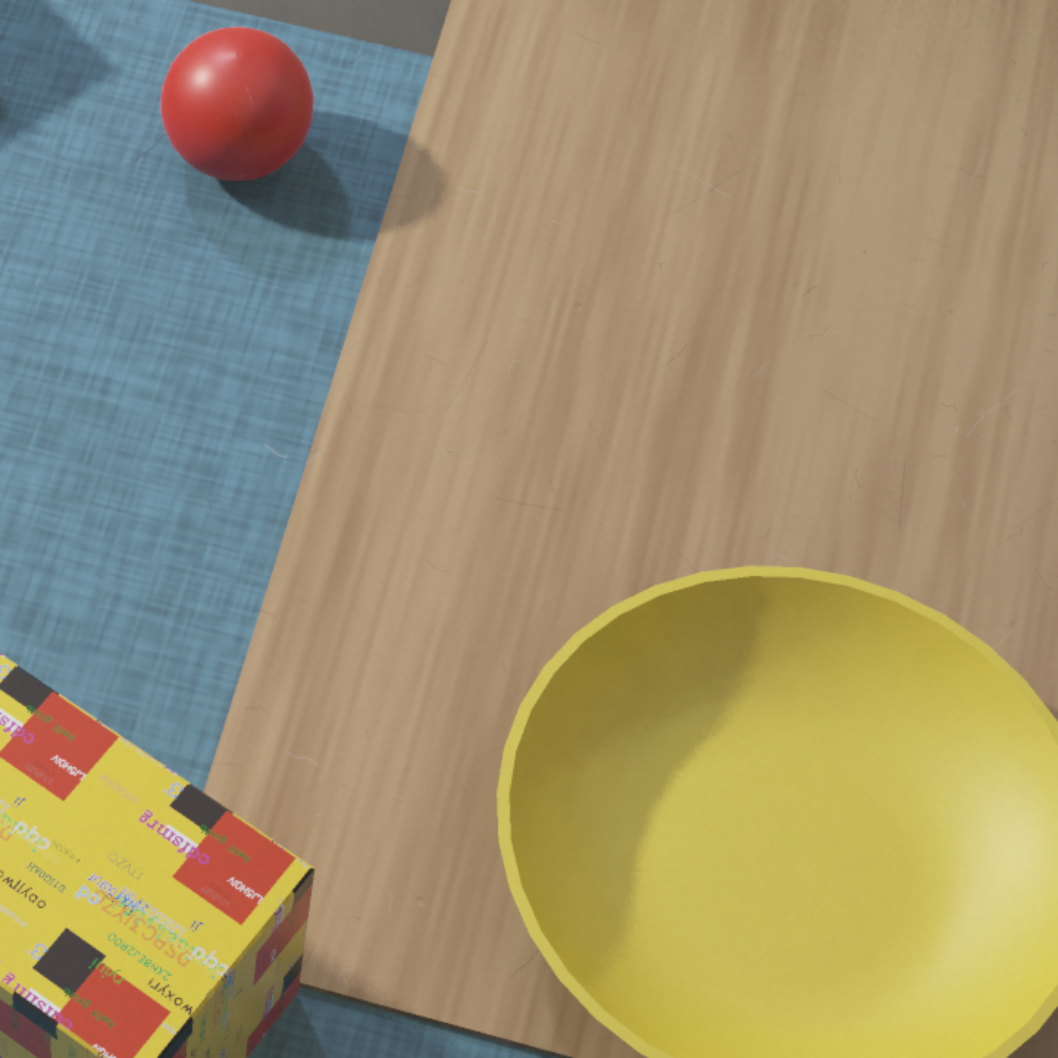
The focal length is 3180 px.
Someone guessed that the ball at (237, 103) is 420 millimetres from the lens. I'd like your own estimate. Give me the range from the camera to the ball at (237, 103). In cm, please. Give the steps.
True span ≈ 4.2 cm
Opposite edges: (182, 157), (289, 50)
Span in pixels = √((289 - 182)² + (157 - 50)²) = 151 px
Distance = focal length × true span / span in pixels = 3180 × 4.2 / 151 = 88.5 cm
